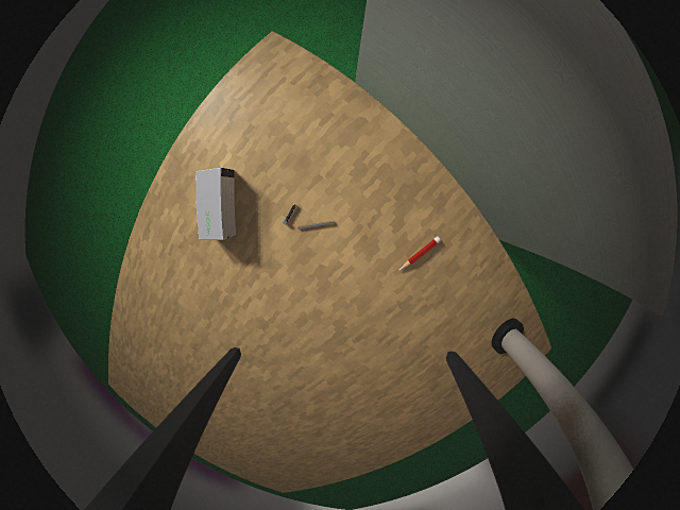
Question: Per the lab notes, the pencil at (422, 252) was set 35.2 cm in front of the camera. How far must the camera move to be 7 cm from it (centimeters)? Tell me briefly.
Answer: Going by the figure you gave, it's 28.2 cm.

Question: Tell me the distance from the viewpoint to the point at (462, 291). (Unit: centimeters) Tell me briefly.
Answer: The depth is 38.3 cm.

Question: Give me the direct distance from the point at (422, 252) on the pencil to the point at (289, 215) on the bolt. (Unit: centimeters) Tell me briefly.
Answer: 22 cm

